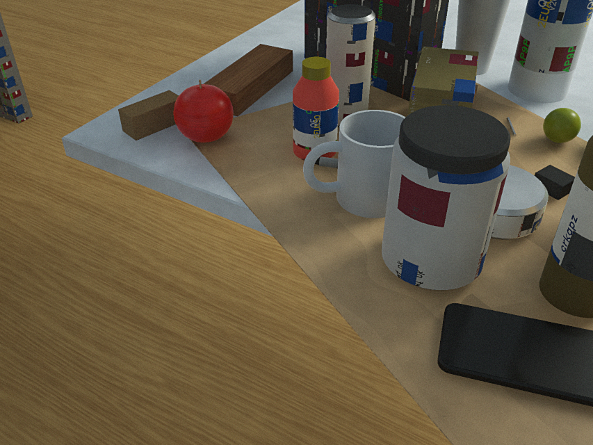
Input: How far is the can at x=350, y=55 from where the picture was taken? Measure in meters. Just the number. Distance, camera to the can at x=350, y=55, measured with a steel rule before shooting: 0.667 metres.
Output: 0.667
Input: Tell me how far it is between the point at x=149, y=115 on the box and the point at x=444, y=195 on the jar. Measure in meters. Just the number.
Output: 0.401
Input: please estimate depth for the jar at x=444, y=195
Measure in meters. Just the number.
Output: 0.447
